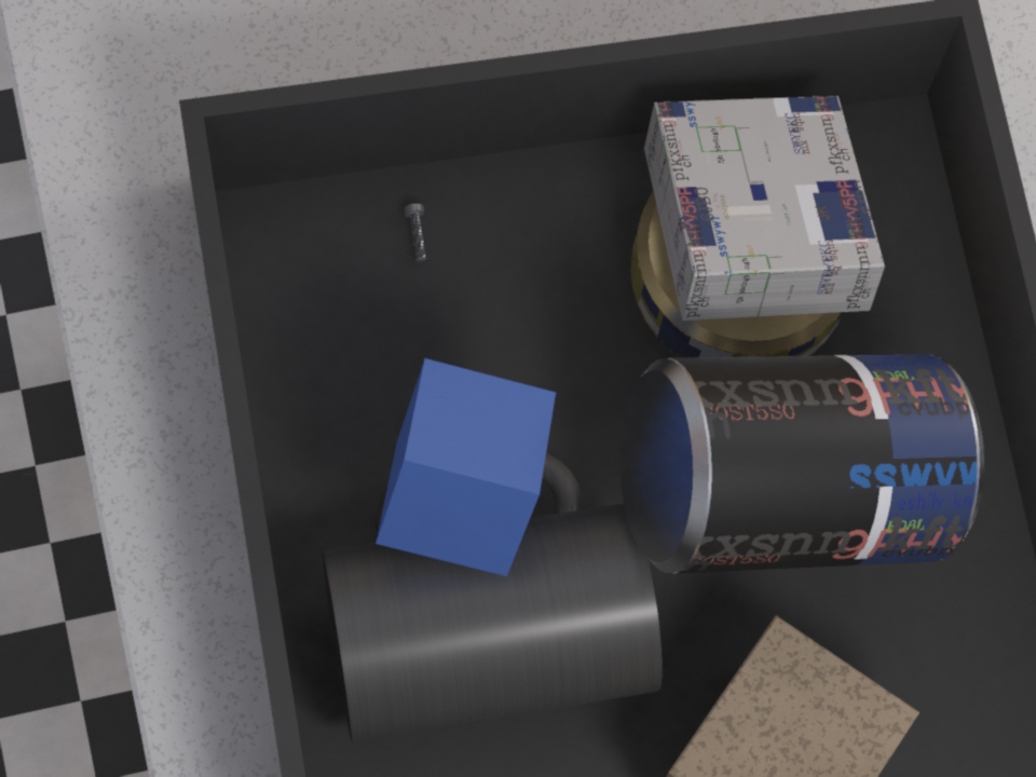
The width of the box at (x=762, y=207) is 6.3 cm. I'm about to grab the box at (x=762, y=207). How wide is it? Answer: 6.3 cm
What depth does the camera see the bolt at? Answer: 93.7 cm
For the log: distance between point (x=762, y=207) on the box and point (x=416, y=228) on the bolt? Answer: 12 cm
